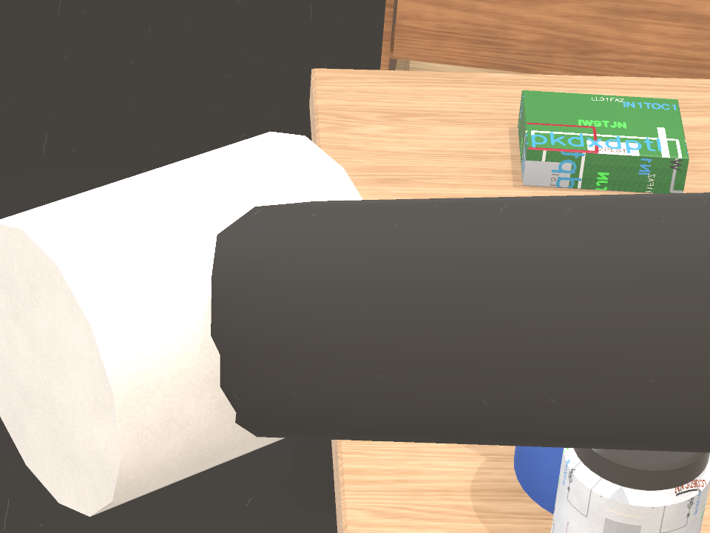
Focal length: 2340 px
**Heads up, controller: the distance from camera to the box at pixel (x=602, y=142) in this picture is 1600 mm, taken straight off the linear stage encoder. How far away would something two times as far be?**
3200 mm.

